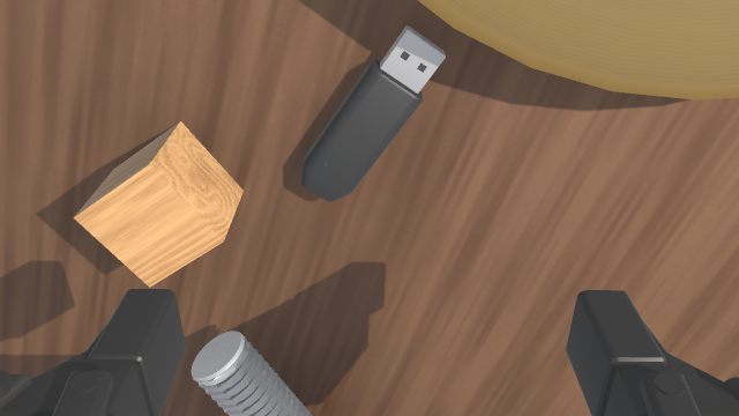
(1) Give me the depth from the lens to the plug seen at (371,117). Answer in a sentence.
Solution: The plug seen at (371,117) sits 15.4 cm from the camera.
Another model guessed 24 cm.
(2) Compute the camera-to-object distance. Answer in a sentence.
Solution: Seen from the camera, the plug seen at (371,117) lies at a depth of 15.4 cm.
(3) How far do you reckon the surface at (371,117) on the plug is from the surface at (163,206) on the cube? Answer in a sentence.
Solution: The straight-line distance between the surface at (371,117) on the plug and the surface at (163,206) on the cube is 5.7 cm.
